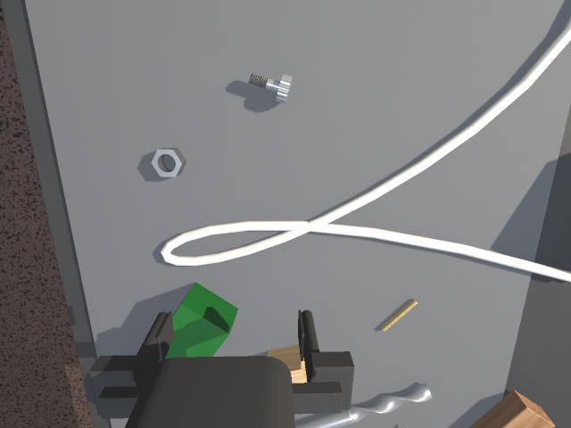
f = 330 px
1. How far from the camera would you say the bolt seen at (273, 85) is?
I'd say 17.8 cm.
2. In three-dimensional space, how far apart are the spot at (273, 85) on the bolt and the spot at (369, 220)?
Close to 9.8 cm.
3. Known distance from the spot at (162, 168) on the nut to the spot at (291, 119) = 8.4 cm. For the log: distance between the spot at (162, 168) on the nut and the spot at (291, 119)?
I get 8.4 cm.
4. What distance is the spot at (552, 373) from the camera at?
The camera is 24.1 cm from the spot at (552, 373).
